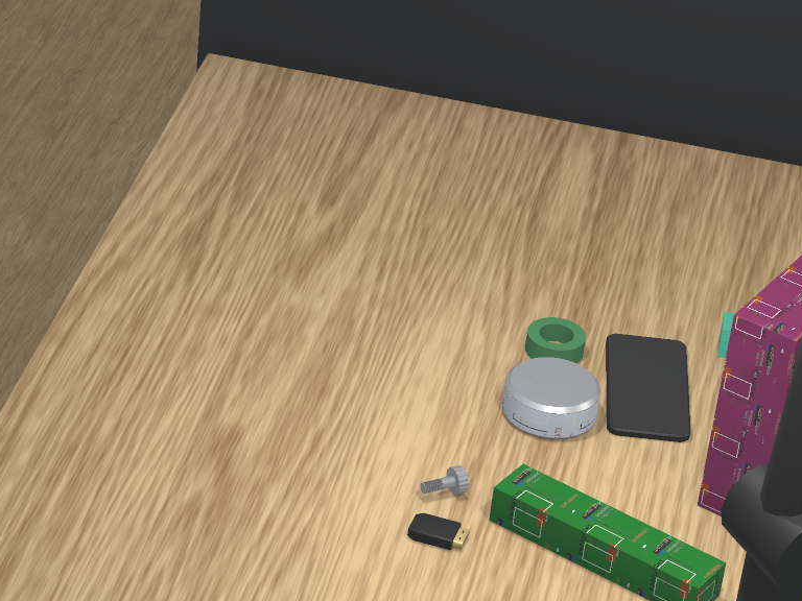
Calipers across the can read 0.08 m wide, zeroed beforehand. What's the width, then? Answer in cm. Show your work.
Physical span ~ 8.0 cm (as stated)
So the width is 8.0 cm.
